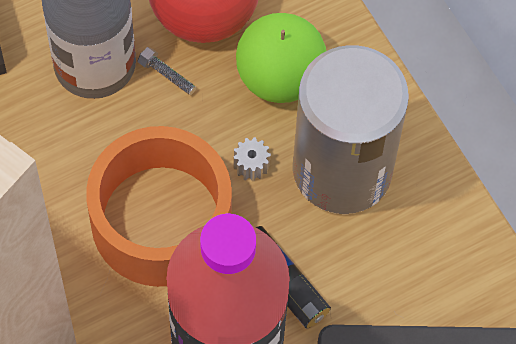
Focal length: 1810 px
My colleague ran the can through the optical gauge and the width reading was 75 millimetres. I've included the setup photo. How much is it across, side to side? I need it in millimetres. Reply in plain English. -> The physical width of the can comes out to 75 millimetres.
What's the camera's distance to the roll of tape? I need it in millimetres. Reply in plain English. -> In camera coordinates, the roll of tape has a depth of 1404 millimetres.
